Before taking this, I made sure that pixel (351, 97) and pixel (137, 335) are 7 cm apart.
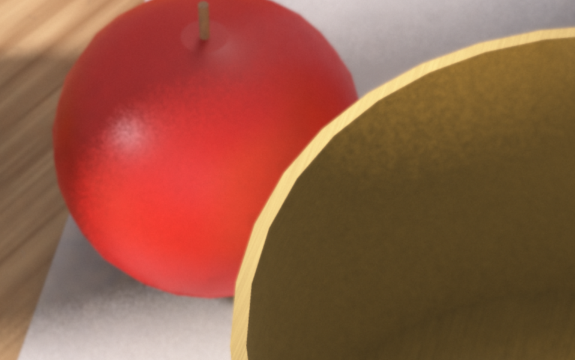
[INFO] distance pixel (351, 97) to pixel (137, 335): 7 cm
